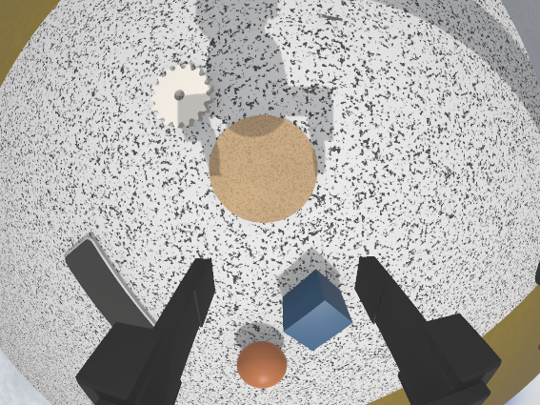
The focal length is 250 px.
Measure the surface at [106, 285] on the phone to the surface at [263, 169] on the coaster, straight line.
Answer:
Approx. 9.1 in.
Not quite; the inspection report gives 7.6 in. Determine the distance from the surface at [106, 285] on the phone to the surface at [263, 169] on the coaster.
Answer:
7.6 in.
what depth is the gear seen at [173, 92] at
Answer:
Approx. 6.1 in.
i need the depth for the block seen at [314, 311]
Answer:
Approx. 6.1 in.
